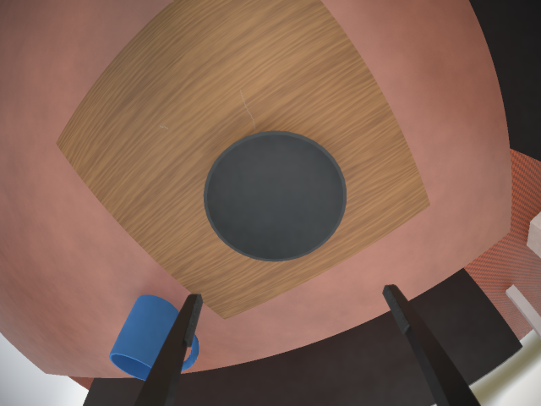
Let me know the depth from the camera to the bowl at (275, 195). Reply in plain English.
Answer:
That's 0.21 metres.
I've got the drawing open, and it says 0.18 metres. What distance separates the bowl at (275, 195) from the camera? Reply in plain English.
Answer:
0.18 metres.
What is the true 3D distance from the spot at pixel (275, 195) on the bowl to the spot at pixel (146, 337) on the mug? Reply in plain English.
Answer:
0.18 metres
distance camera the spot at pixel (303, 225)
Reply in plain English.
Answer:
It's 0.19 metres away.
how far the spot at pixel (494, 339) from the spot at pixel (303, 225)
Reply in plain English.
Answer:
0.45 metres
